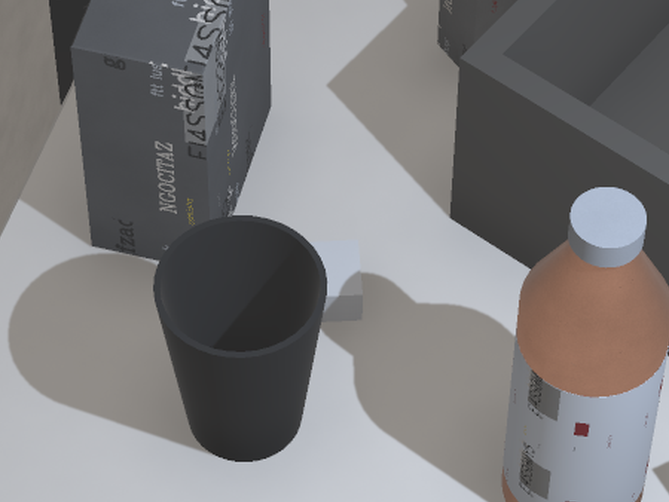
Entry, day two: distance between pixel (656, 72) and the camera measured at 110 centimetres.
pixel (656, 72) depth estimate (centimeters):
110
